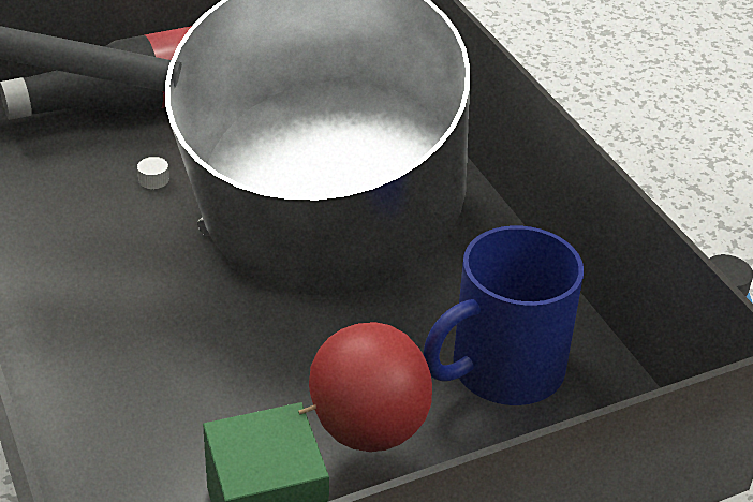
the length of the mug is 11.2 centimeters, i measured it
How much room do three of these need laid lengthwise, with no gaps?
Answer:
33.6 centimeters
